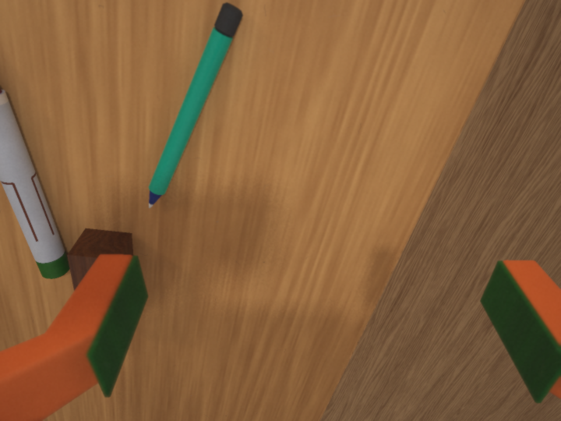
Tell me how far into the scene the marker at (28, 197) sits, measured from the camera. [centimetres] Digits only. 17.9
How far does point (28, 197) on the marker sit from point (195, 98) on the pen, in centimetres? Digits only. 9.3
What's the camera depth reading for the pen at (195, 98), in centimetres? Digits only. 16
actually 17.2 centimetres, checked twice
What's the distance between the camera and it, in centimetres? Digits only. 17.2
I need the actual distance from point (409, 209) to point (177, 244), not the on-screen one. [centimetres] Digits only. 13.4
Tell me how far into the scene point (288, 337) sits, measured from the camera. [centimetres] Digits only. 27.4
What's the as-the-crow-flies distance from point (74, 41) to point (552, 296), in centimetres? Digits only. 19.5
